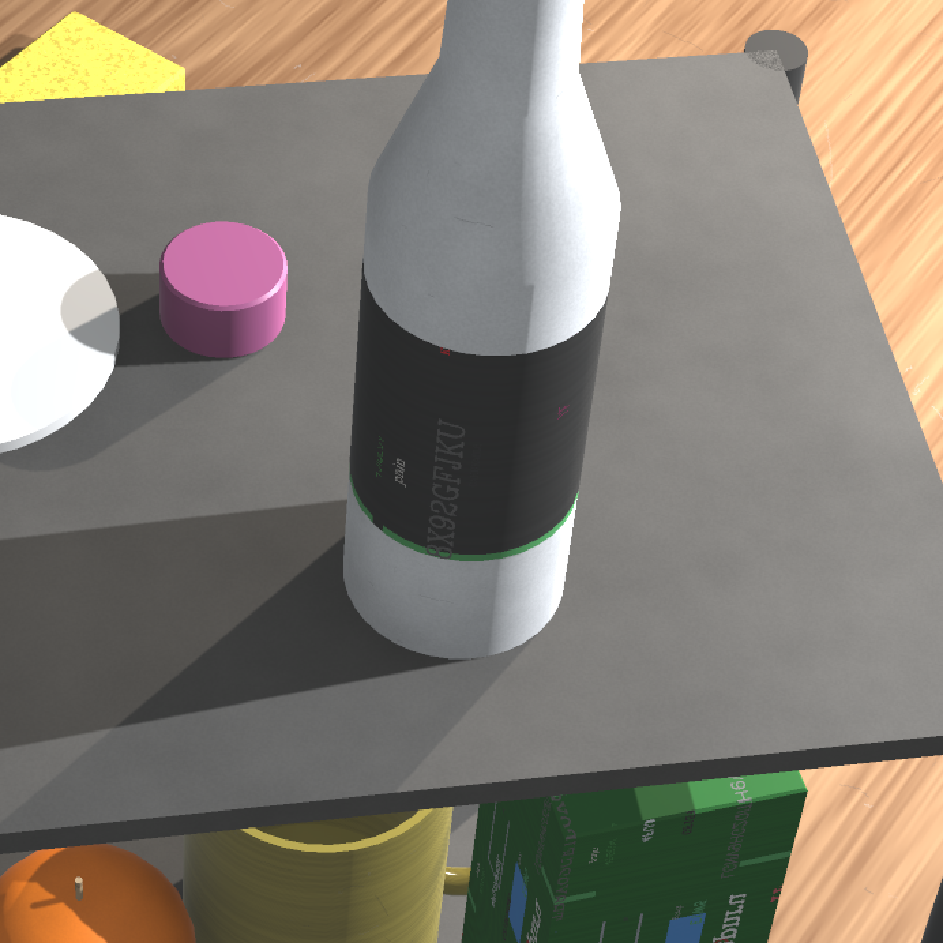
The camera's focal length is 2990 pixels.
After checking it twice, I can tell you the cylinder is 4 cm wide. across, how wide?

4 cm wide.

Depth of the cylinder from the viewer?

95 cm.

